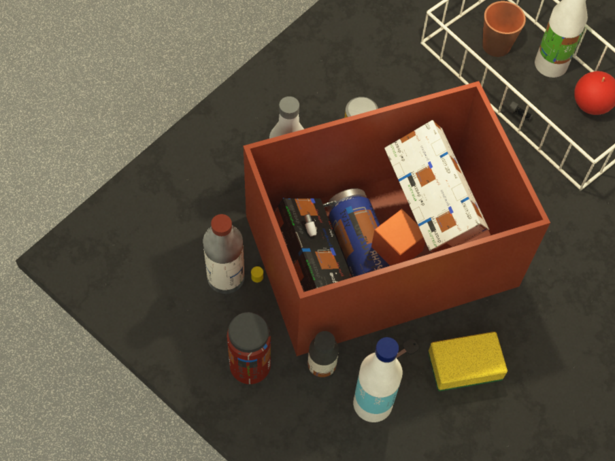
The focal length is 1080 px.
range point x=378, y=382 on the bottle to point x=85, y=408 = 1.2 metres
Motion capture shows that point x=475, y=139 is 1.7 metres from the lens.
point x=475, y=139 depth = 1.7 metres
